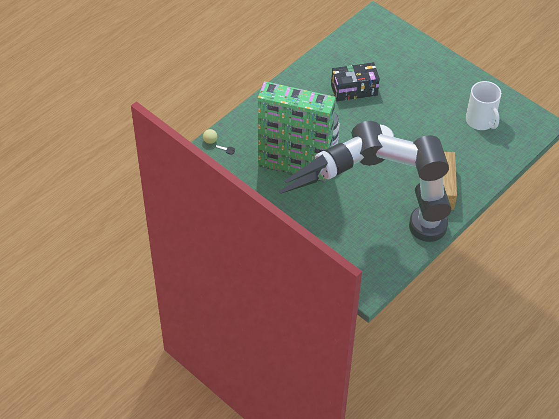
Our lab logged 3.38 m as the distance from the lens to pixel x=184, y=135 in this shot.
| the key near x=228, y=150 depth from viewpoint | 2.44 m |
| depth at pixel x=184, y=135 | 3.38 m |
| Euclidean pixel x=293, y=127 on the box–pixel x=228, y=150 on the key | 0.2 m |
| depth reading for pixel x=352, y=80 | 2.49 m |
